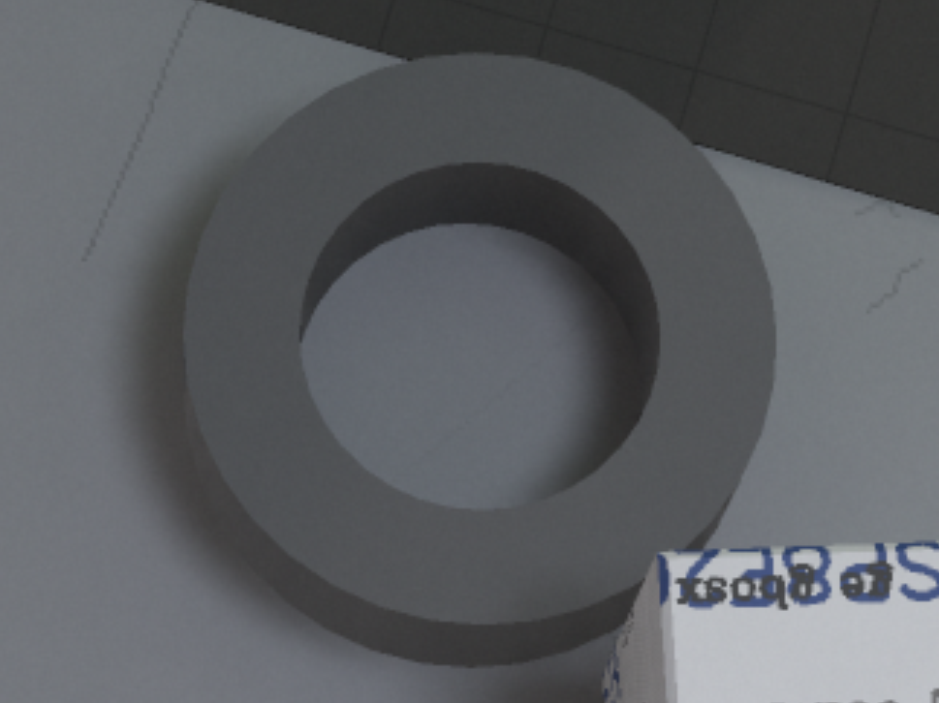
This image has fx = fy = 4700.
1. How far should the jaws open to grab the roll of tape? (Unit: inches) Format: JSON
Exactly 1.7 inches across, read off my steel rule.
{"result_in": 1.7}
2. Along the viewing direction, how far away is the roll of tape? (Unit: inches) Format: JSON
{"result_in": 13.8}
